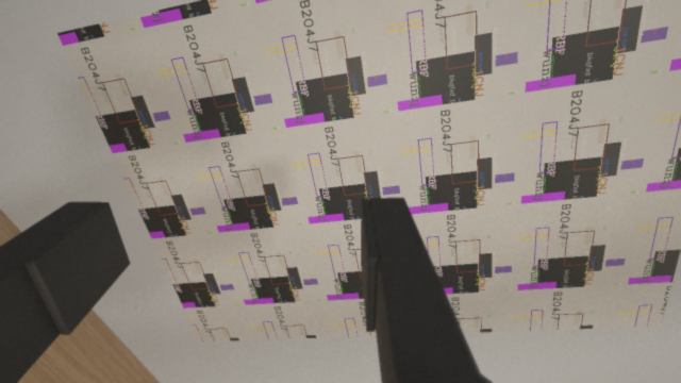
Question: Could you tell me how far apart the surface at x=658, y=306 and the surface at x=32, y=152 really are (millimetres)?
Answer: 371mm

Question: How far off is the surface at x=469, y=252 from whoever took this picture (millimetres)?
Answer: 198mm

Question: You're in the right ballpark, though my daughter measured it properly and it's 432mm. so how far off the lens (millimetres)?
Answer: 432mm

